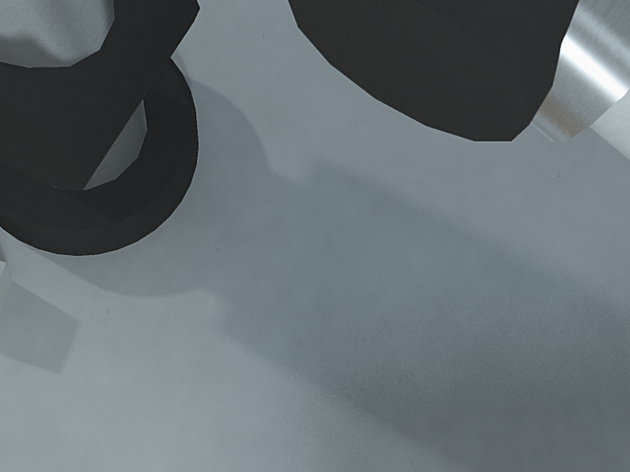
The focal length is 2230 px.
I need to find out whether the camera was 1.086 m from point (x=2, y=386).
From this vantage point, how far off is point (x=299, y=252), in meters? 1.249
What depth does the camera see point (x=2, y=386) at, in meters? 1.221
